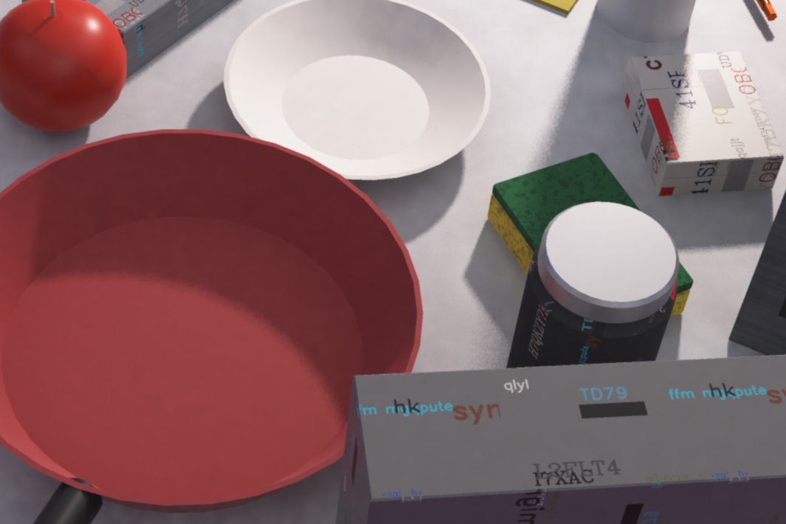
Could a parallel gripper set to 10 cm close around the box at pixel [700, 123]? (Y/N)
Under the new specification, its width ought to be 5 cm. Y
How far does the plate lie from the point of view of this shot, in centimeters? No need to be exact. 104
